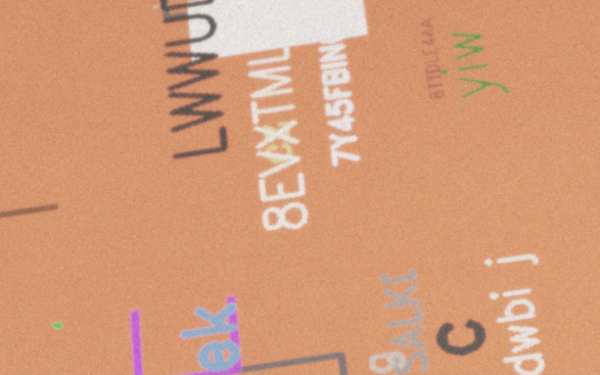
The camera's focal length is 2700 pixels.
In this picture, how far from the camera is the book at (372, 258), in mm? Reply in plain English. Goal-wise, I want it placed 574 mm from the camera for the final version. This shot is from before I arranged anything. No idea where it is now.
The book at (372, 258) sits about 528 mm away.
